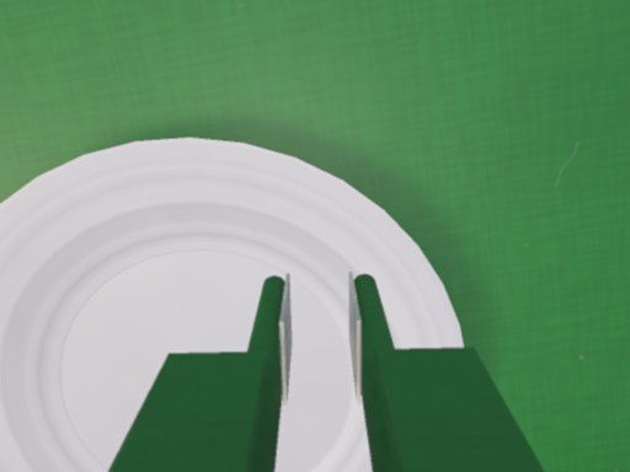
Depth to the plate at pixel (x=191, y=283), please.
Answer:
23.2 cm.
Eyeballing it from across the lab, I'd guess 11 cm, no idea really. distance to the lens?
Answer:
23.2 cm.
